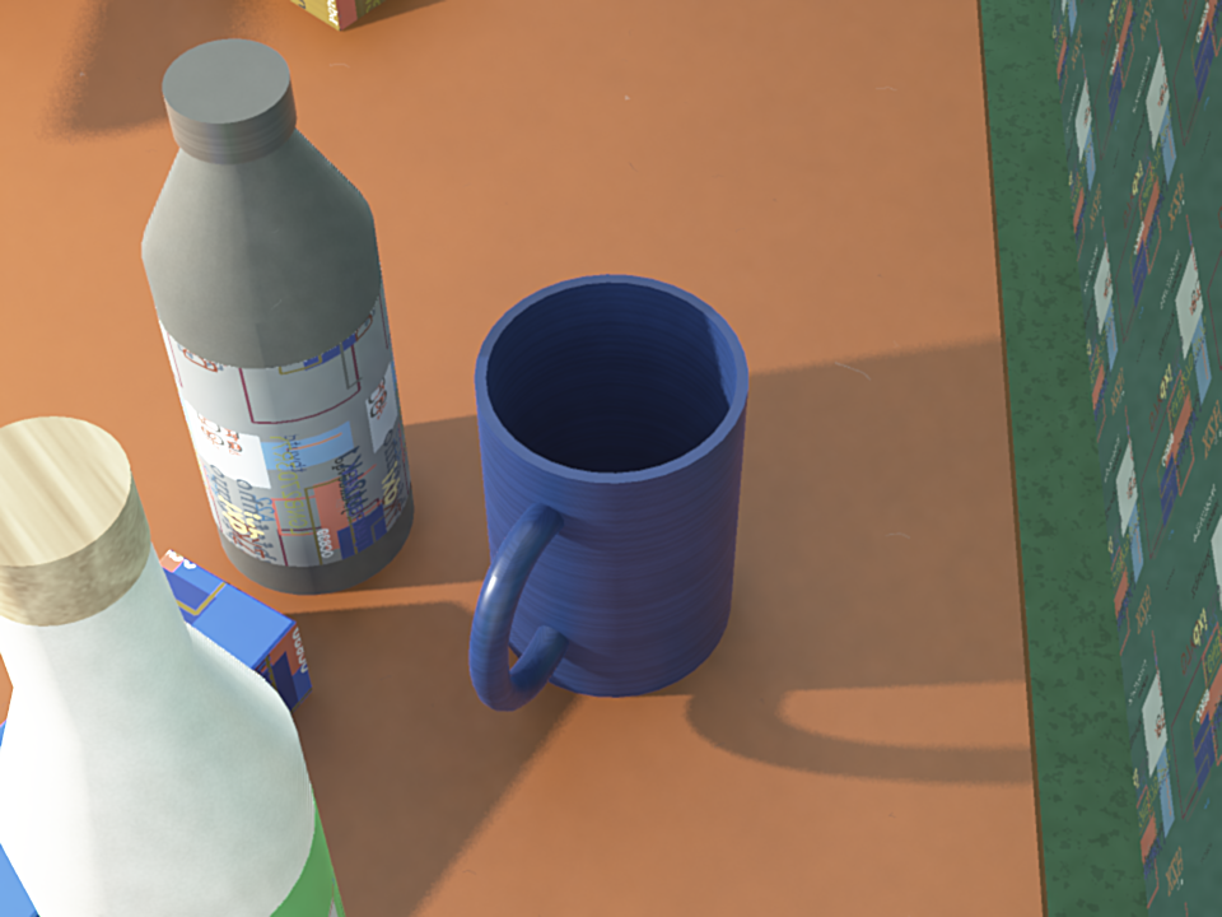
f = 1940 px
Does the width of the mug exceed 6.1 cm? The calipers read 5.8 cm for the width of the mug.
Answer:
No.
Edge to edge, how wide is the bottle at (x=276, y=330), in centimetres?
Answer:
5.1
